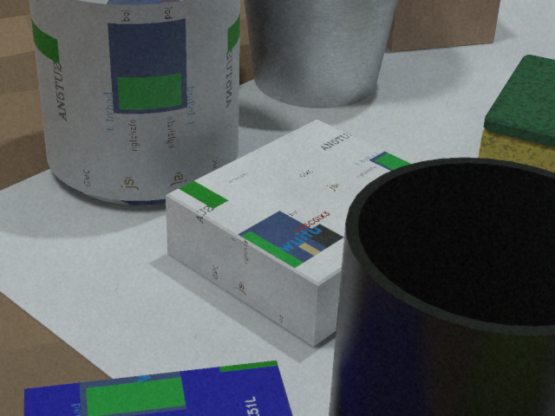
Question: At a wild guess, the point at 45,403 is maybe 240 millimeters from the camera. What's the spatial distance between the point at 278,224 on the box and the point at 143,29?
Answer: About 86 millimeters.

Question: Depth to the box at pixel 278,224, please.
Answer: About 351 millimeters.

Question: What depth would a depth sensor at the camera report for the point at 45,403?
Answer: About 273 millimeters.

